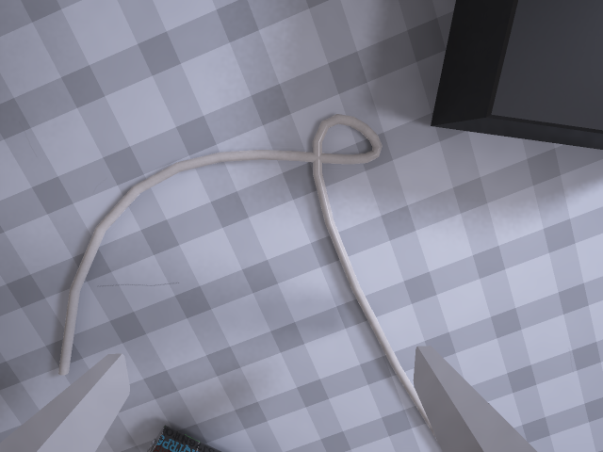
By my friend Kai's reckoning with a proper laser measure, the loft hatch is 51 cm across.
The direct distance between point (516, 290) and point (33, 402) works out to 22 cm.
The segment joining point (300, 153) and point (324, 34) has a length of 4 cm.
